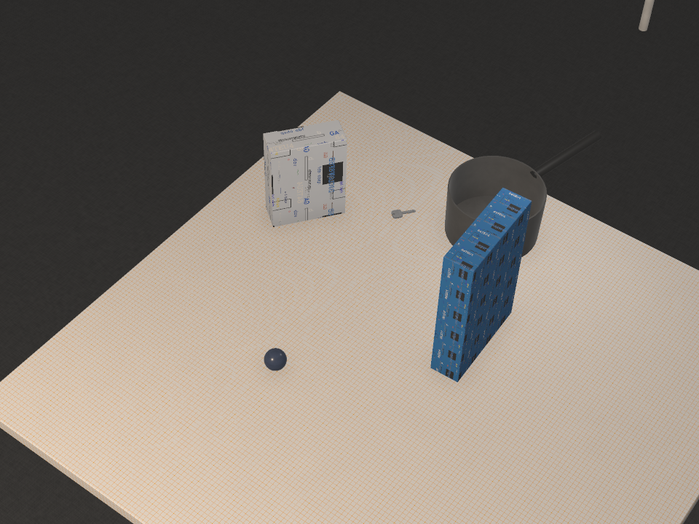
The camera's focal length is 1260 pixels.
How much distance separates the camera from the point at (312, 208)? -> Approximately 2.6 meters.
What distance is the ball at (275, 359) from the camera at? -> Approximately 2.3 meters.
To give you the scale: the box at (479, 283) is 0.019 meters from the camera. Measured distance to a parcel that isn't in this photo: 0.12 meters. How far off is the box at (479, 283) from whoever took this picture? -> I think there's been a mix-up: it looks like 2.2 meters, not 0.019 meters.
